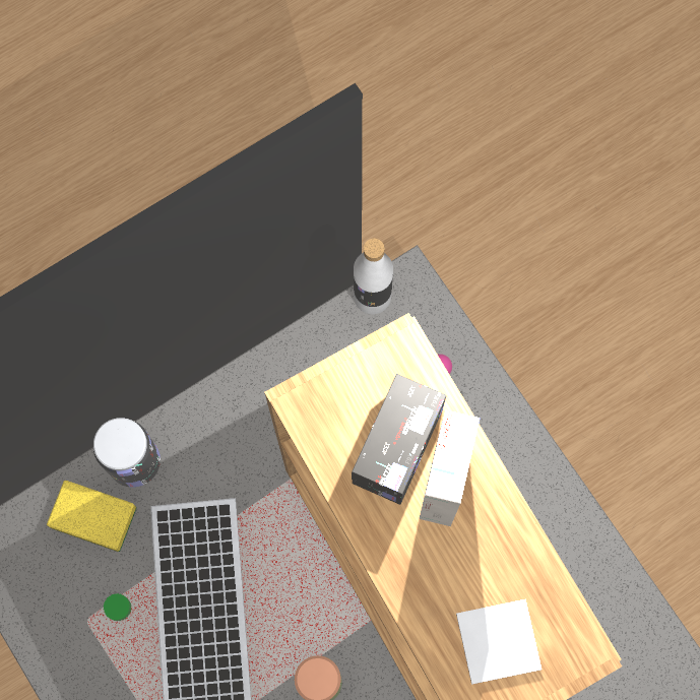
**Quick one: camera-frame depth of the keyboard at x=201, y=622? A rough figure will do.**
~2.1 meters

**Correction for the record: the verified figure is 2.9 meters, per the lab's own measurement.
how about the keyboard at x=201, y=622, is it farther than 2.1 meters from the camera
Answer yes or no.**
Yes

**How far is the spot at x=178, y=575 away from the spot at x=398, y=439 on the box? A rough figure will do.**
~0.9 meters

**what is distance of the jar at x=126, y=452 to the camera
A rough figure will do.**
~2.8 meters

